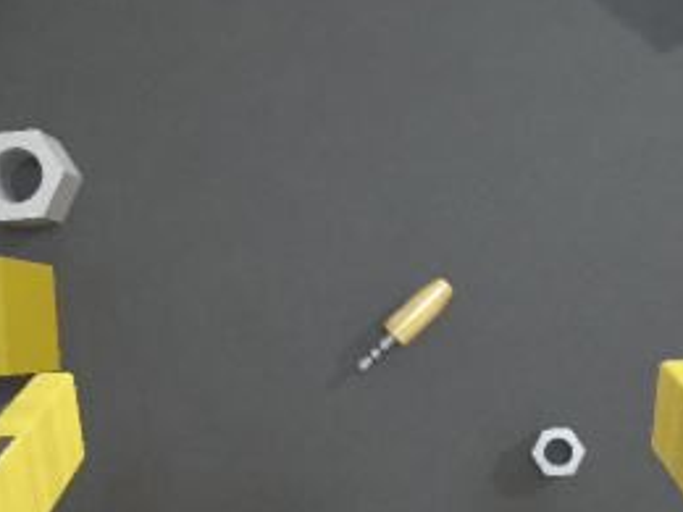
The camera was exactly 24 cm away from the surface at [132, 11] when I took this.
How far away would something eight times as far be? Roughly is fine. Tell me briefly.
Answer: It works out to 192 cm.
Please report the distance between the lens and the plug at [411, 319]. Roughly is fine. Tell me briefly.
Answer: 22 cm.
